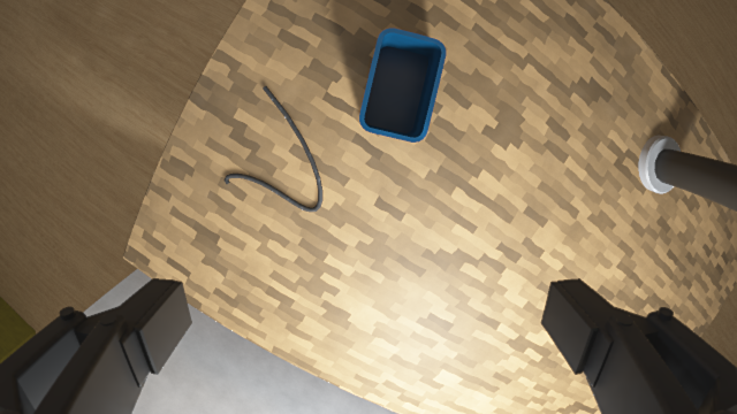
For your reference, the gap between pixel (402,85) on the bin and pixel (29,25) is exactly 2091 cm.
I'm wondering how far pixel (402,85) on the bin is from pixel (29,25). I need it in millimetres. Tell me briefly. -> 2091 cm can't be right. It looks like about 2091 millimetres.
